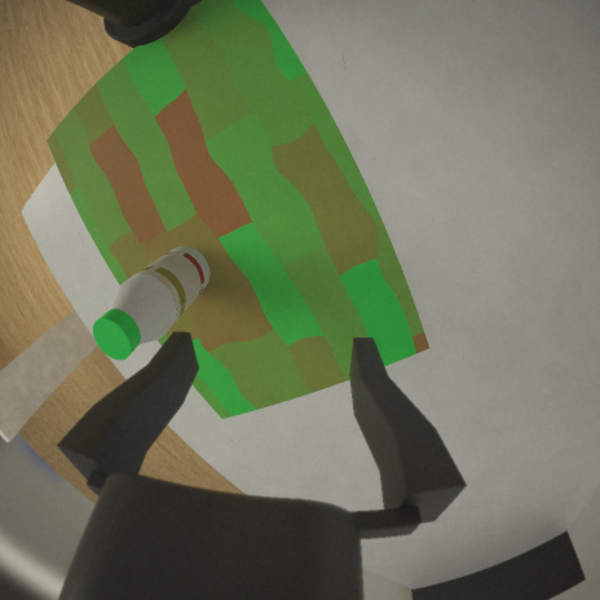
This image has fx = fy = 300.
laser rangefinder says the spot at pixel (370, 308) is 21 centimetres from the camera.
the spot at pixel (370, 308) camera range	21 centimetres
